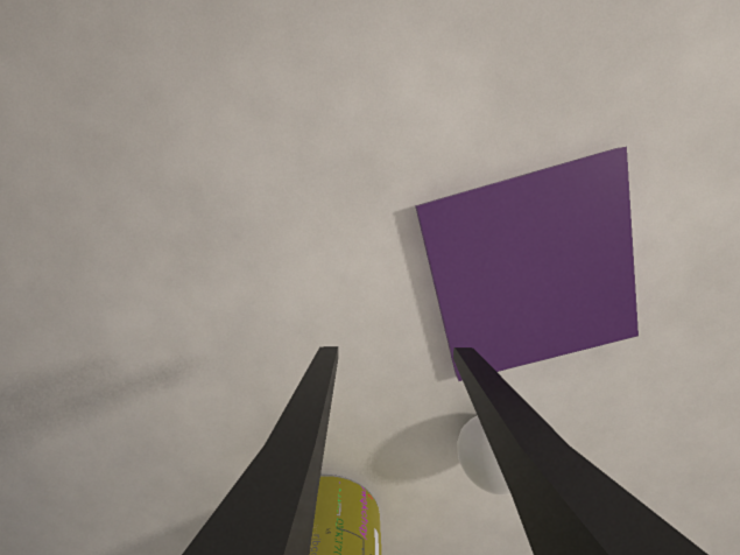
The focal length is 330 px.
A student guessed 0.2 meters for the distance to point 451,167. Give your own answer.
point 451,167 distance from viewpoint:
0.172 meters
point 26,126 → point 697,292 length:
0.377 meters
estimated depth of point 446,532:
0.241 meters
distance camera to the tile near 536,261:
0.179 meters
